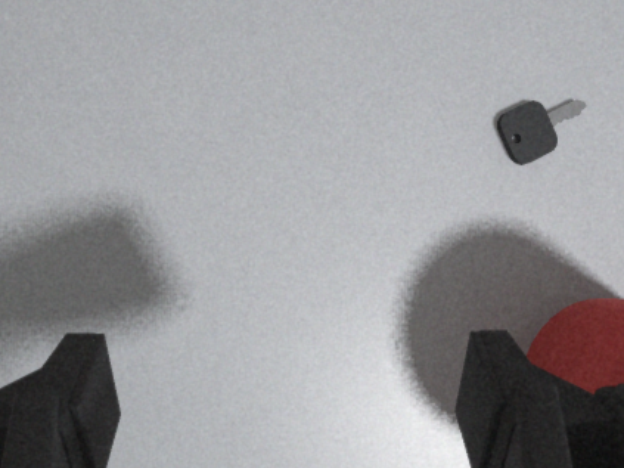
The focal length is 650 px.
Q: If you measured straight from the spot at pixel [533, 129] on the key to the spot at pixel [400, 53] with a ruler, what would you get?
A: 6.1 cm
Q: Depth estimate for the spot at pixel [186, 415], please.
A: 21.8 cm
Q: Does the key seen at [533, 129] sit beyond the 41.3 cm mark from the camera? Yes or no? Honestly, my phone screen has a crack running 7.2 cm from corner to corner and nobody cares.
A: no
